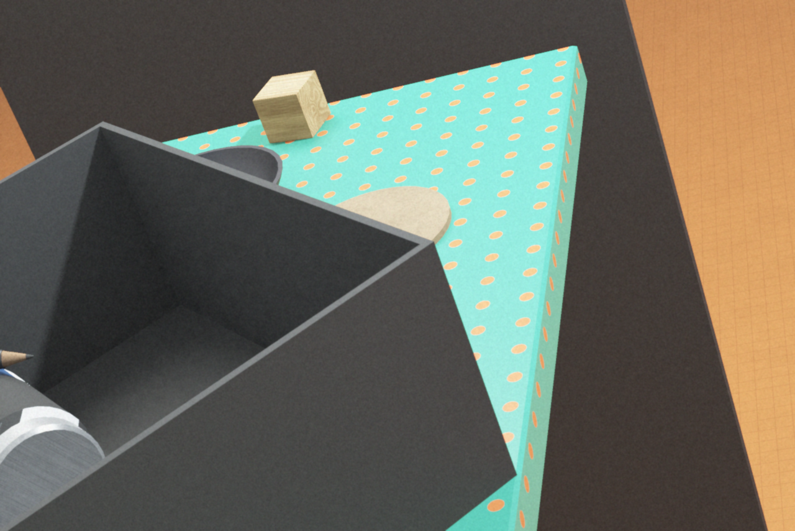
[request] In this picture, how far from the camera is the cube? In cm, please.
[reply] 107.1
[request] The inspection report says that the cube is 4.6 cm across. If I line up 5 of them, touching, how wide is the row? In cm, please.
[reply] 23
